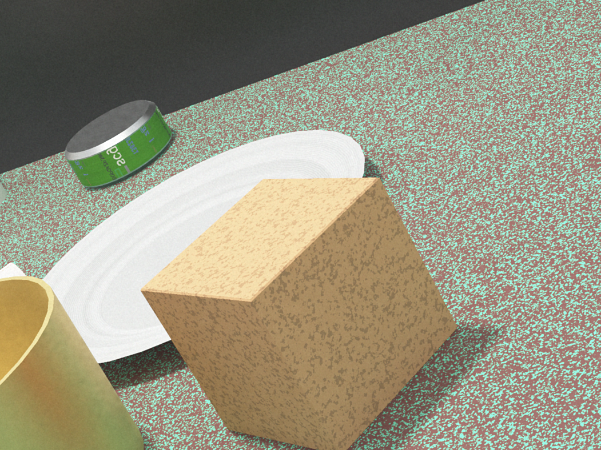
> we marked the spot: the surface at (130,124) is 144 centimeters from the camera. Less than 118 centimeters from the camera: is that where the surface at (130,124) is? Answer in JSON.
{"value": false}
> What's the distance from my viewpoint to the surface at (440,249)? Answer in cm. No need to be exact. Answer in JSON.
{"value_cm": 99}
